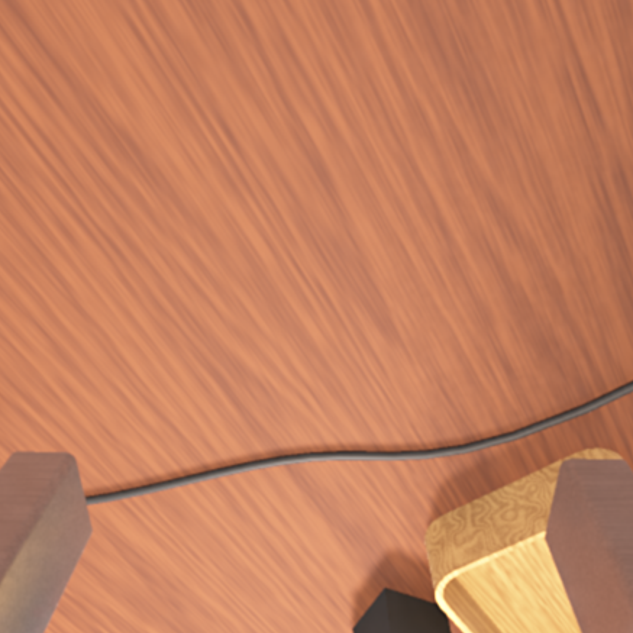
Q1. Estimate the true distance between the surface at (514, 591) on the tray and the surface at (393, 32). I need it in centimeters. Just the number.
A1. 26.4

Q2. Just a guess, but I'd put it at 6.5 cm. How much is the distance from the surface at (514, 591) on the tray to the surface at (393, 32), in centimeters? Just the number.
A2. 26.4

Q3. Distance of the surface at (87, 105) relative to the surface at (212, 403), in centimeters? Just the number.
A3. 12.1

